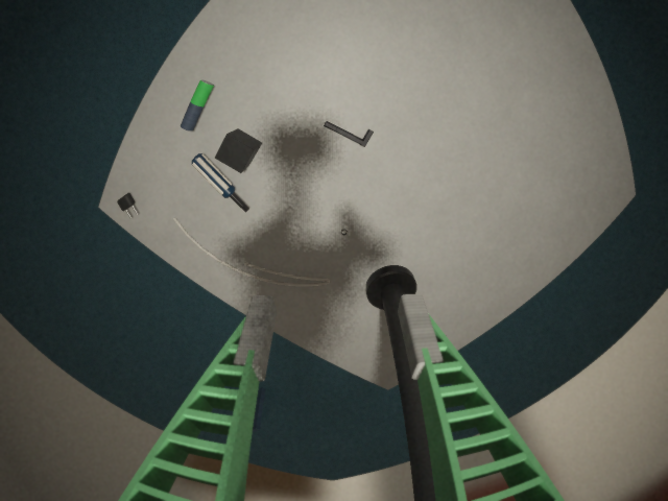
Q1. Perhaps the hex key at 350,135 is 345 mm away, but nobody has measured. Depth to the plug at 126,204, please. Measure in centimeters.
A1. The plug at 126,204 sits about 37.1 centimetres away.

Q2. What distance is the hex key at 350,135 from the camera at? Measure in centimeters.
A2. About 34.4 centimetres from the camera.

